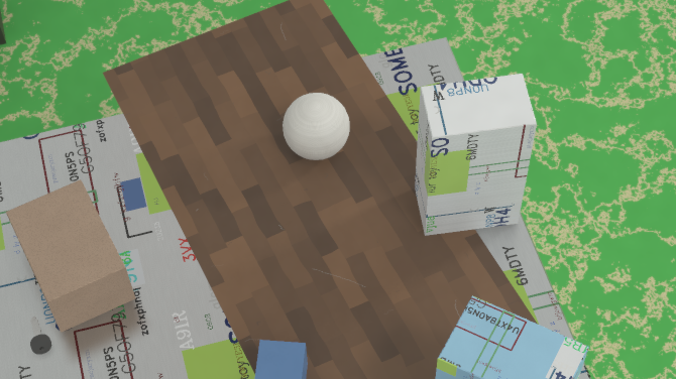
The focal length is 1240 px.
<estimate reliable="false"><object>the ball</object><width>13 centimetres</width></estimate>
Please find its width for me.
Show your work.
Distance ~ 121.4 cm
Endpoints: (283, 126), (349, 126)
Size in pixels = 349 - 283 = 66 px
True size = distance * size in pixels / focal length = 121.4 * 66 / 1240 = 6.5 cm
